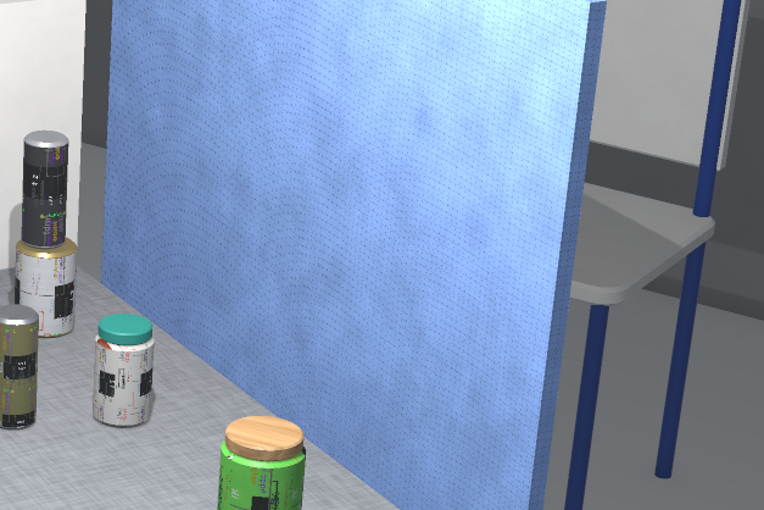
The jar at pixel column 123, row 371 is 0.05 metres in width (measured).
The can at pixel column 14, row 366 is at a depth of 2.31 metres.
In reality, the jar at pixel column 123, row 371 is 0.05 metres wide.
